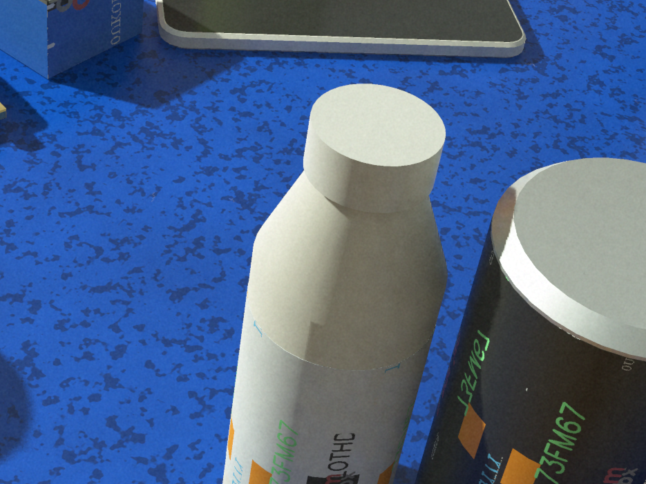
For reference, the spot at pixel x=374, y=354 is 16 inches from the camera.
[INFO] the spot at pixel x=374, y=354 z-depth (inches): 16
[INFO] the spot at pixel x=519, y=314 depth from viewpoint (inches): 15
